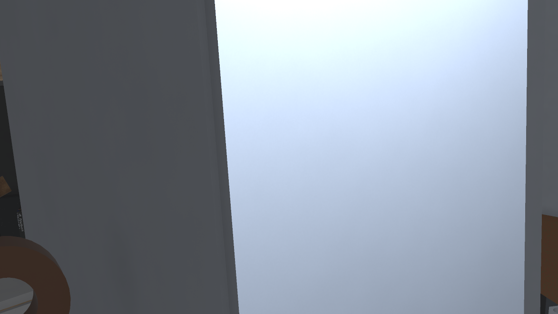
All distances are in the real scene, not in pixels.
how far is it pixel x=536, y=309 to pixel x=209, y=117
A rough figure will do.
0.63 m.
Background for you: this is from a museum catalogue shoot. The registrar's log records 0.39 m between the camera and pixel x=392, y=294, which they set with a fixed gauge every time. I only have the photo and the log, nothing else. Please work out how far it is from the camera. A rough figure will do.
0.39 m.
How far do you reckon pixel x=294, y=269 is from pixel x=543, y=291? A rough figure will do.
2.86 m.
